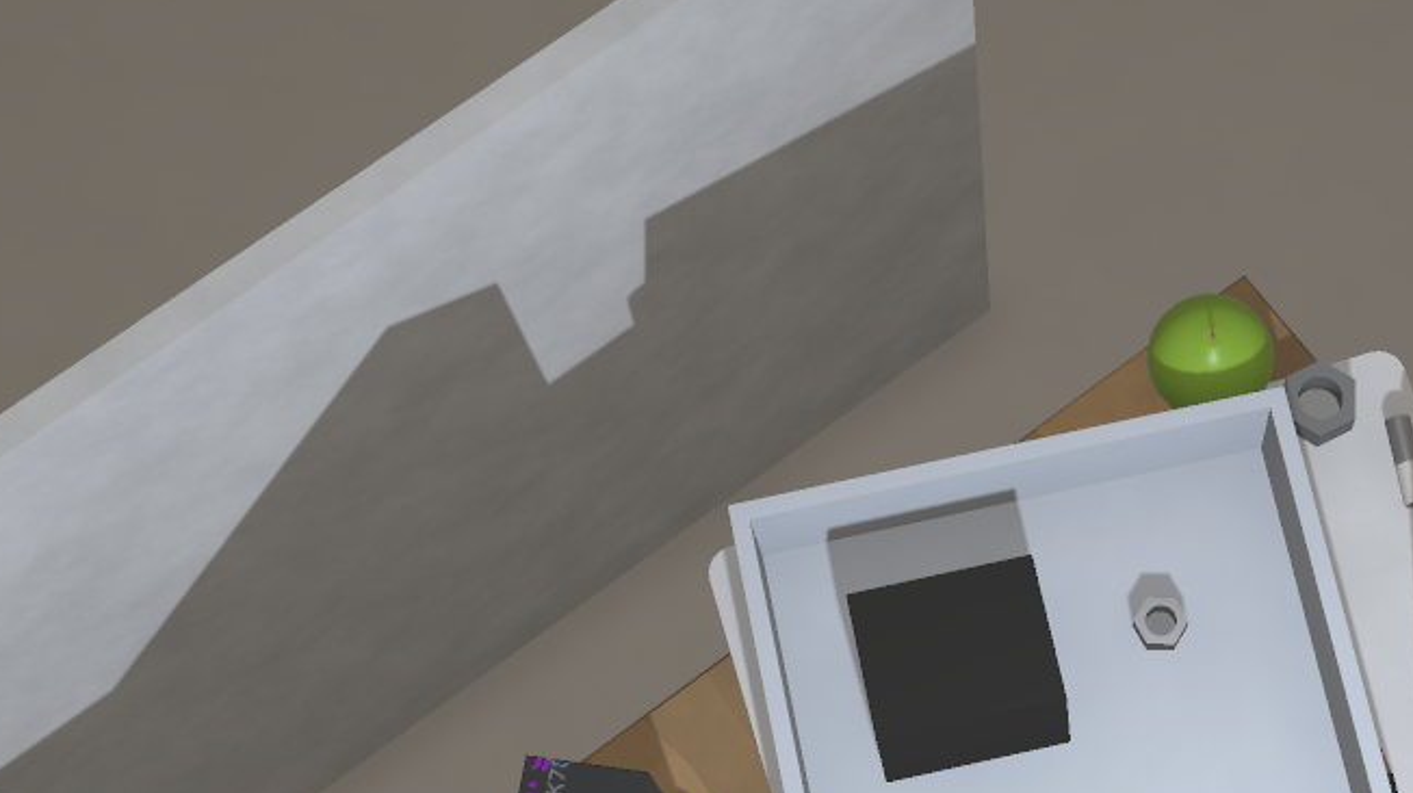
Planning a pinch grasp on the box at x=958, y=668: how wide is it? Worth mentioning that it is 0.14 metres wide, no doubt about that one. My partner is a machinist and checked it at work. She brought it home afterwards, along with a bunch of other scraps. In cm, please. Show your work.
Physical size = 14.0 cm, as given
There's nothing to calculate: the width is 14.0 cm.
